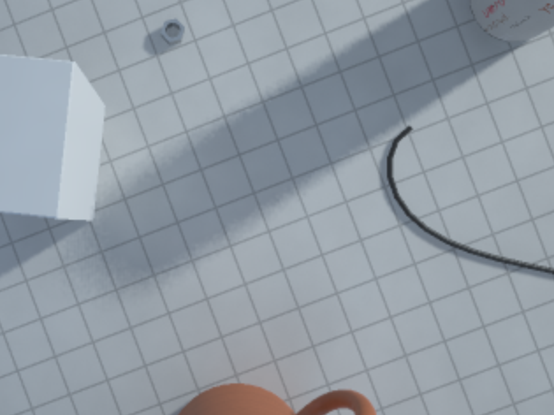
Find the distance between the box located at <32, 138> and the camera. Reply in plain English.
The box located at <32, 138> sits about 9.1 inches away.
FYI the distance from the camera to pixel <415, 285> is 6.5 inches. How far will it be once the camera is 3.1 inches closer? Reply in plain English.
Going by the figure you gave, it's 3.4 inches.
